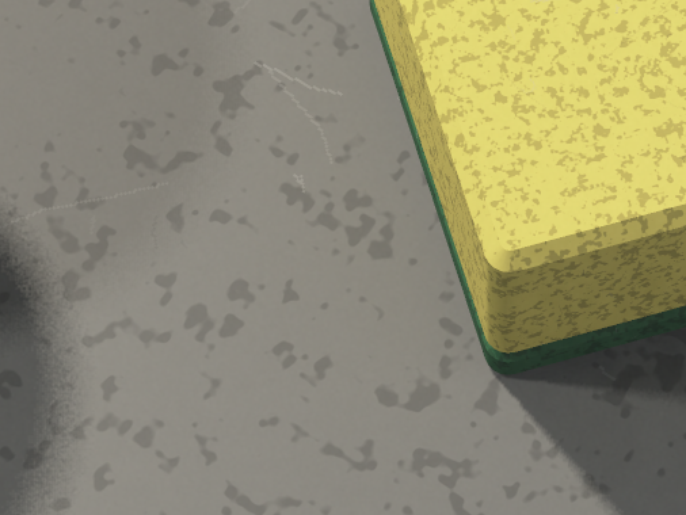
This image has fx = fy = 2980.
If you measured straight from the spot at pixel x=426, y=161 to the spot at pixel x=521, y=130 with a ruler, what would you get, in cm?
3.3
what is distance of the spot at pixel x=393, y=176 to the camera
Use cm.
41
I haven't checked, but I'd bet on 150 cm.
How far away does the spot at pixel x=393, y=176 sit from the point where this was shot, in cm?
41
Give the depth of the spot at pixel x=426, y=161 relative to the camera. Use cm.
40.4
